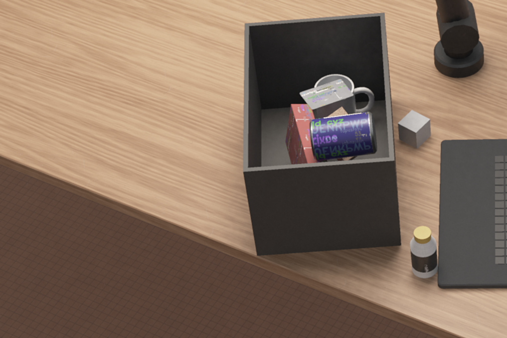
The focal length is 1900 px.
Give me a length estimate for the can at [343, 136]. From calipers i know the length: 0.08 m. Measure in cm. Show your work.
Real size = 8.0 cm (your figure)
There's nothing to calculate: the length is 8.0 cm.
